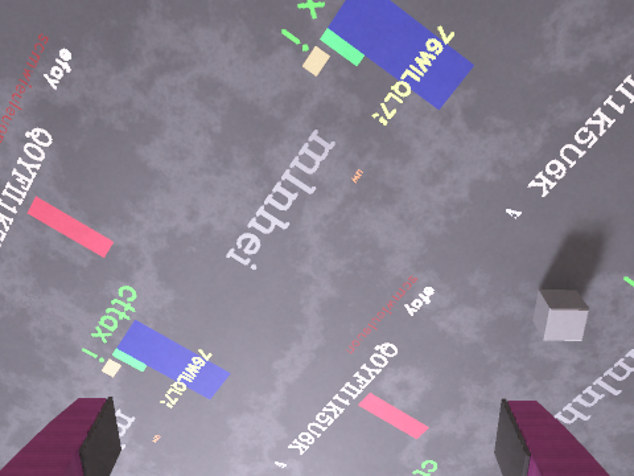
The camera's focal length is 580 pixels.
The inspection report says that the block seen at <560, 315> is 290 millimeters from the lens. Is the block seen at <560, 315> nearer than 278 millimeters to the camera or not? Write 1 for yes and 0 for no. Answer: 0
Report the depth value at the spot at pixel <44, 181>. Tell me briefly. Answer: Relative to the camera, the spot at pixel <44, 181> sits at a depth of 291 millimeters.
